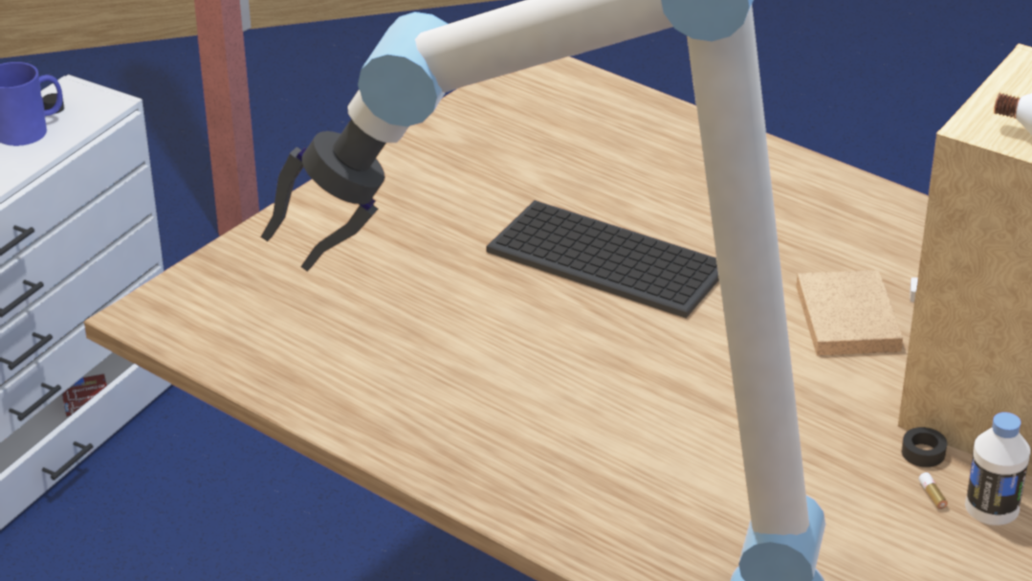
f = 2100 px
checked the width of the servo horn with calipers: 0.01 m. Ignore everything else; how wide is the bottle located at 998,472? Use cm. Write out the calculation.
Distance ≈ 236.8 cm
Edge pixels: (972, 464), (1026, 473)
Size in pixels = √((1026 - 972)² + (473 - 464)²) = 55 px
Actual size = distance × size in pixels / focal length = 236.8 × 55 / 2100 = 6.2 cm
